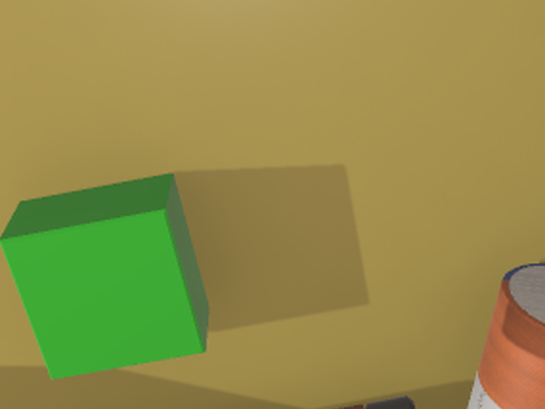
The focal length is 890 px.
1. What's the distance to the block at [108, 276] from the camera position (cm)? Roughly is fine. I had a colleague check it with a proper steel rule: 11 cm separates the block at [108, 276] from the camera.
11 cm.
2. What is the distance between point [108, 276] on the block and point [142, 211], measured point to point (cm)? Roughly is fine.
1 cm.
